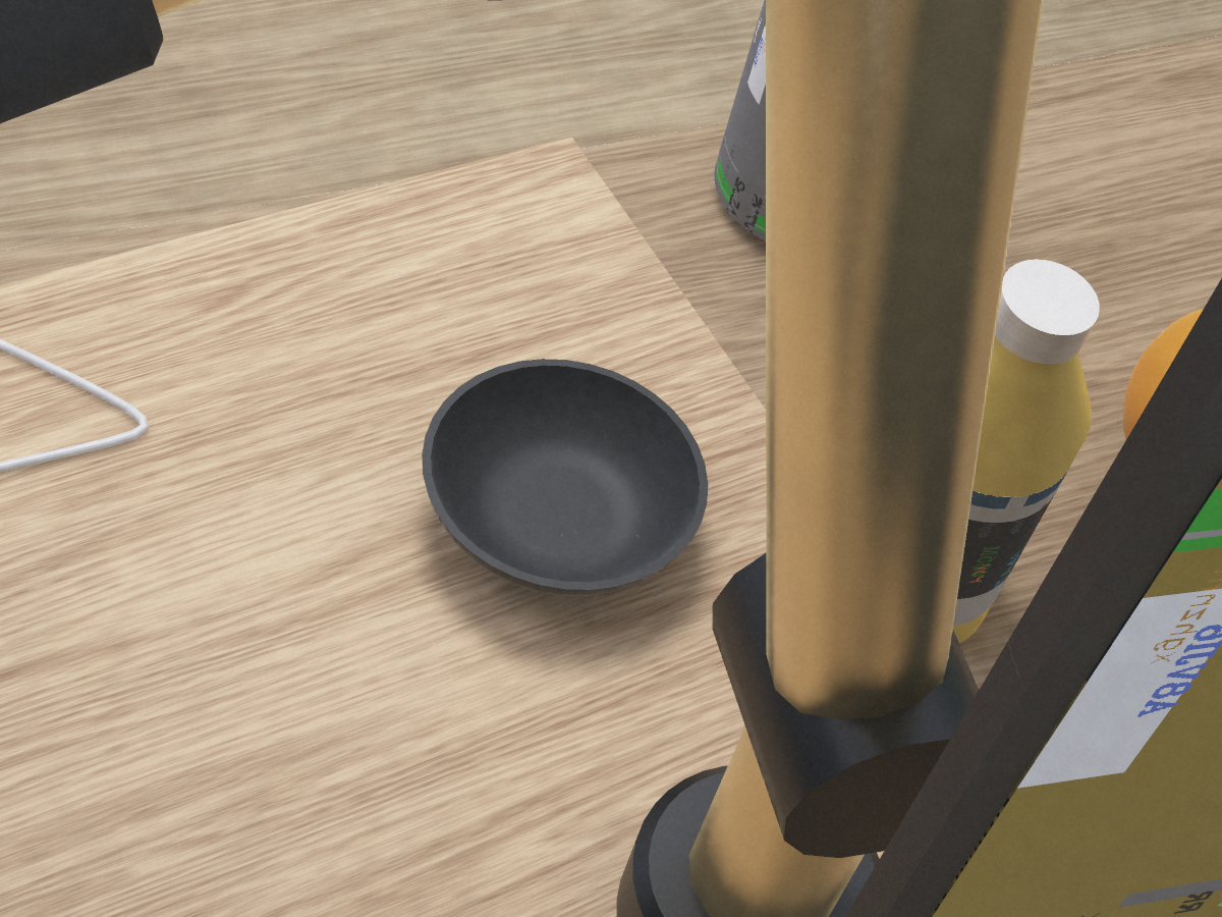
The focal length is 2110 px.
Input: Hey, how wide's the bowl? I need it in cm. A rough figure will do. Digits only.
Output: 10
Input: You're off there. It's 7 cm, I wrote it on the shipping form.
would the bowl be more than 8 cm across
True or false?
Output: false
